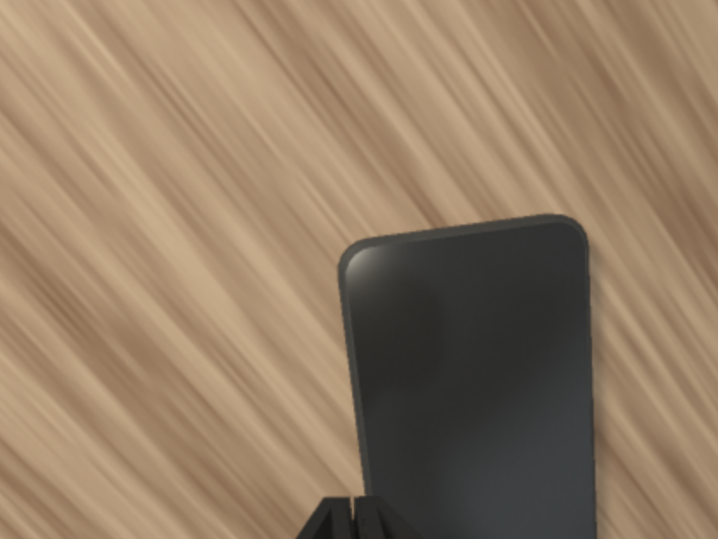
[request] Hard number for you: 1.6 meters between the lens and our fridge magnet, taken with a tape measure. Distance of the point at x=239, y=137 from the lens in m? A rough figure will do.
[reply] 0.15 meters
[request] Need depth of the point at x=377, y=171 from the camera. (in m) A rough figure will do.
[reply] 0.15 meters
